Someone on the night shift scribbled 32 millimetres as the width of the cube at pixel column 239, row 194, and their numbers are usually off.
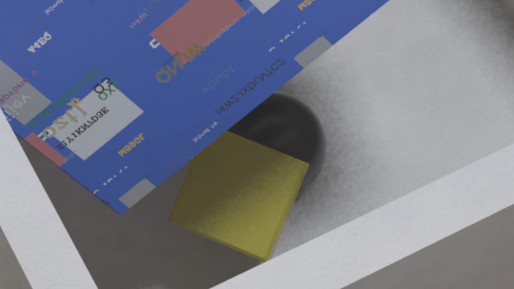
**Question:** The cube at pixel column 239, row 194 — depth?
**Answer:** 485 millimetres

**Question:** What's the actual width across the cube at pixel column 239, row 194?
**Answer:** 36 millimetres

